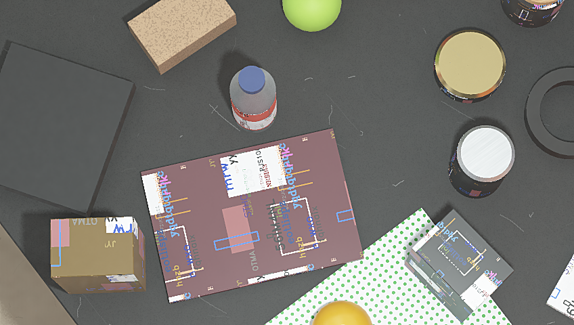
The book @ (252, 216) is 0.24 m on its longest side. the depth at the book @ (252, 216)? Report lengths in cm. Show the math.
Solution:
Physical size = 24.0 cm (as stated)
Edge pixels: (156, 237), (348, 193)
Apparent size = √((348 − 156)² + (237 − 193)²) = 197 px
Focal length ≈ 1750 px
Depth = focal length × physical size ÷ apparent size = 1750 × 24.0 ÷ 197 = 213.2 cm
